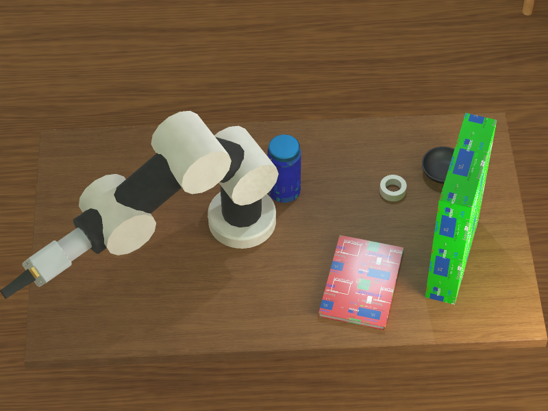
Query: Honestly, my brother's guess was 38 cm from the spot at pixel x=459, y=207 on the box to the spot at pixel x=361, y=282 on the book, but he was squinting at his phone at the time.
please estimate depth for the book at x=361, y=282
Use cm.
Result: 263 cm
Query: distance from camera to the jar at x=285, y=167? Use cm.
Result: 266 cm
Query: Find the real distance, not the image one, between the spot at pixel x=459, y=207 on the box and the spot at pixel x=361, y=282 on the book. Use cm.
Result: 32 cm
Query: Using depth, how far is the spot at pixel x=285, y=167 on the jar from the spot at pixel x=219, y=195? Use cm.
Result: 15 cm
